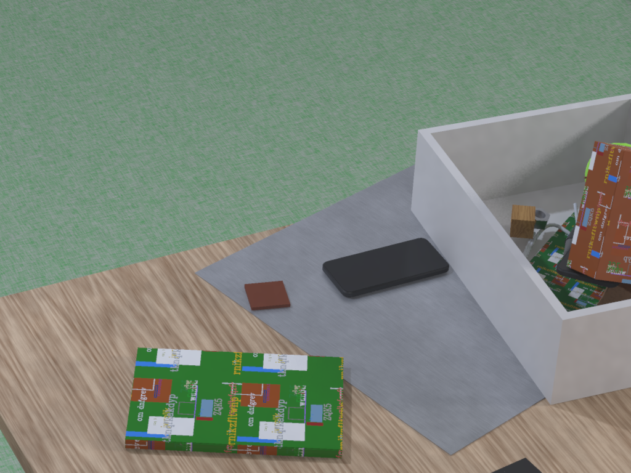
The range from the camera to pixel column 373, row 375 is 2.42m.
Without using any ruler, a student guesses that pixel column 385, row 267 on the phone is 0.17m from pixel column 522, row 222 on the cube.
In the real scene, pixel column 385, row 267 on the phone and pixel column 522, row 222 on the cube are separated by 0.18m, point to point.
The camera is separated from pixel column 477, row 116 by 4.47m.
